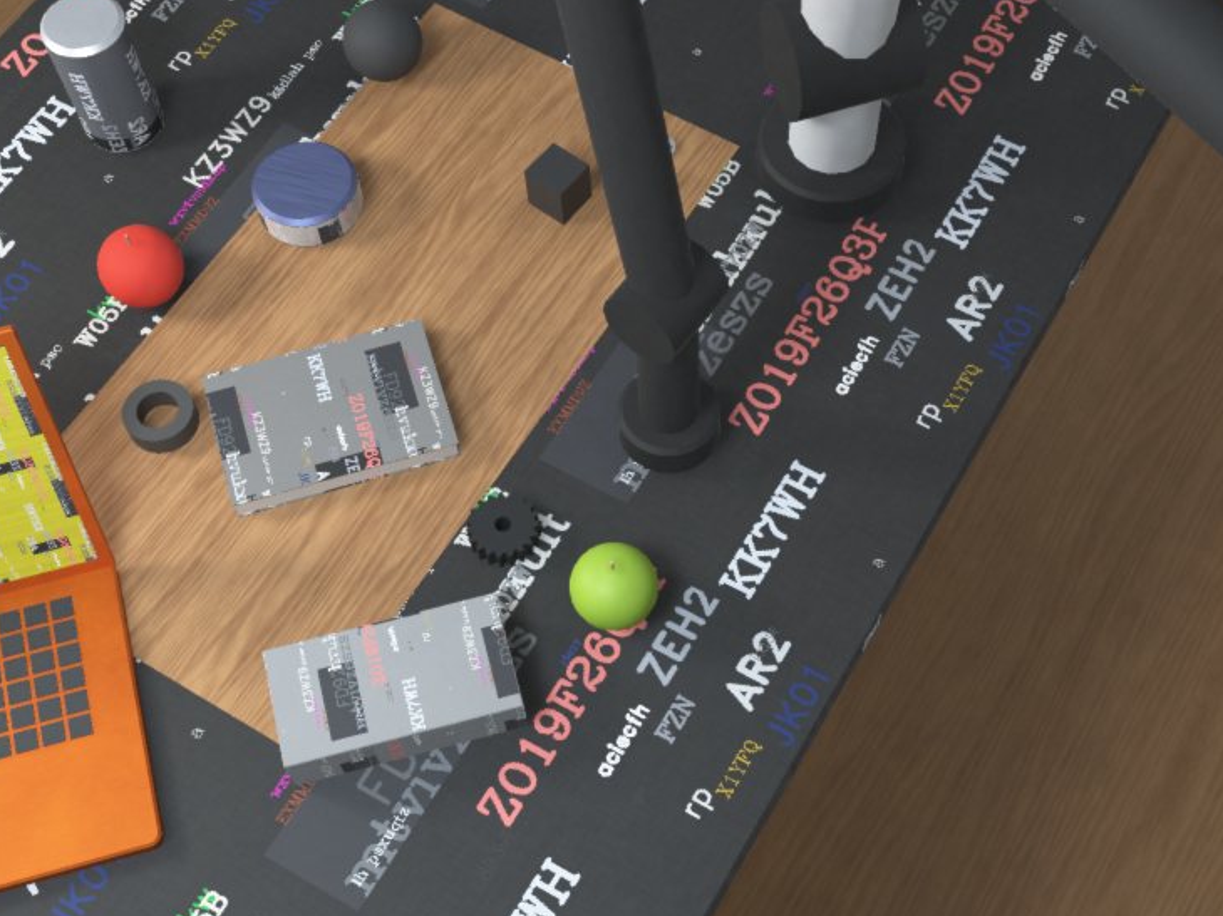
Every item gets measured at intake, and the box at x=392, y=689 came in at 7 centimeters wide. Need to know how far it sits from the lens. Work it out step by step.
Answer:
Actual span ≈ 7.0 cm (your figure)
Edges: (375, 624), (408, 755)
Apparent span = √((408 − 375)² + (755 − 624)²) = 135 px
Focal length ≈ 1740 px
Distance = focal length × actual span / apparent span = 1740 × 7.0 / 135 = 90.2 cm
